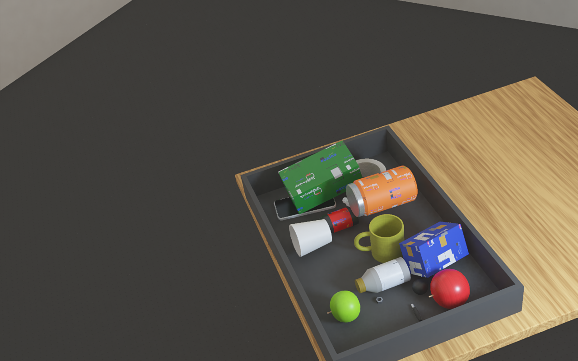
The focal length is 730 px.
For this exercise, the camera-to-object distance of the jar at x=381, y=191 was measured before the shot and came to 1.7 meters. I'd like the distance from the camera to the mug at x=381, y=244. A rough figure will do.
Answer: 1.7 meters
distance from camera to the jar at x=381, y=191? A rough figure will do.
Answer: 1.7 meters
